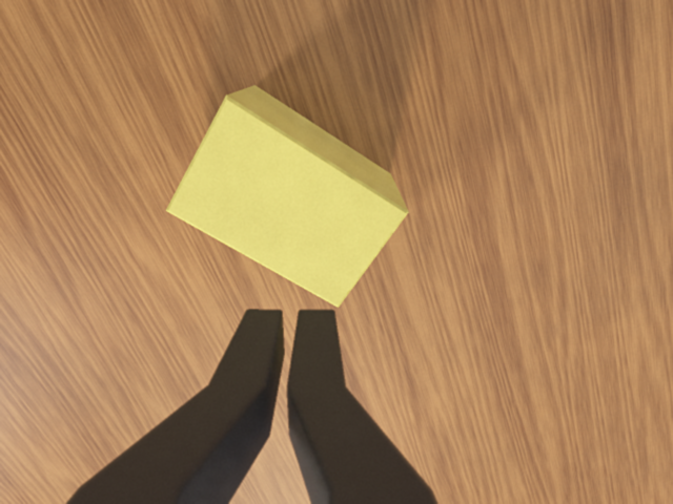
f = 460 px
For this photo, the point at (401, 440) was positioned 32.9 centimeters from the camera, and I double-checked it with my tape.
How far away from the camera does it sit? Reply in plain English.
No need to estimate: it's 32.9 centimeters.
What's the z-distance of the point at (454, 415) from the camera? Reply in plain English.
The camera is 32 centimeters from the point at (454, 415).
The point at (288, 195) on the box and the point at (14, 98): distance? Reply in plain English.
Straight line: 16.5 centimeters.
